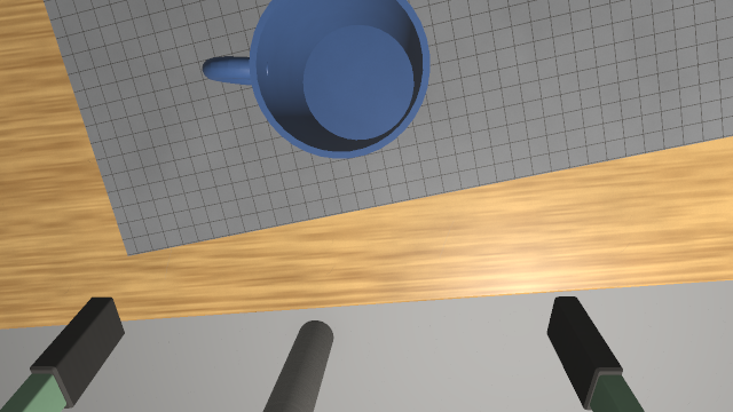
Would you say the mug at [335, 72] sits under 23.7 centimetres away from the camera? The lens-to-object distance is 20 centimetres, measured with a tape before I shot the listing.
Yes
